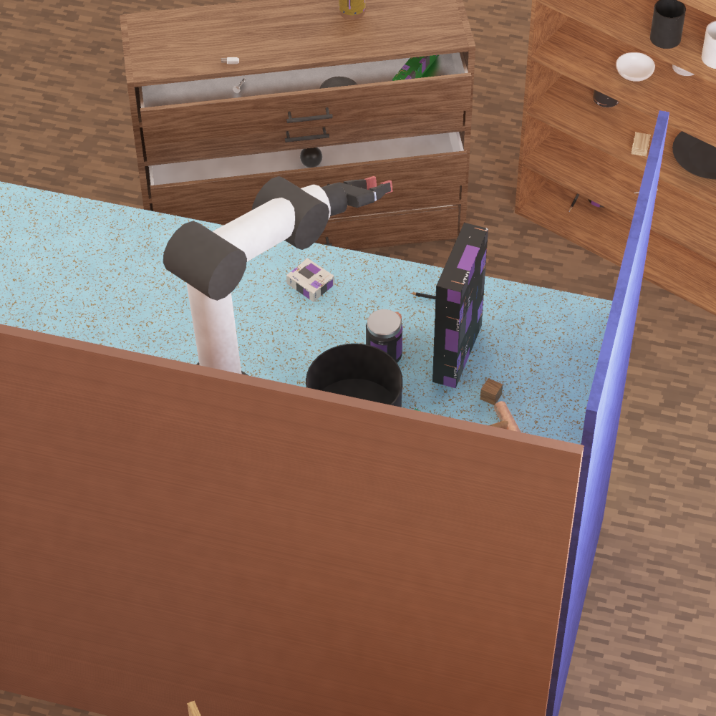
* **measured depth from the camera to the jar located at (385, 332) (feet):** 13.2
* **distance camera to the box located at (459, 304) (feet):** 12.7
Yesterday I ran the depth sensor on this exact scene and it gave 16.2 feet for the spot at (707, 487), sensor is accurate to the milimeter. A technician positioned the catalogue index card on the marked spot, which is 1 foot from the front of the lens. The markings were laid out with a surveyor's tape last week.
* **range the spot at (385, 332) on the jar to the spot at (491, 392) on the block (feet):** 0.8
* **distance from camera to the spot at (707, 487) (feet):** 16.2
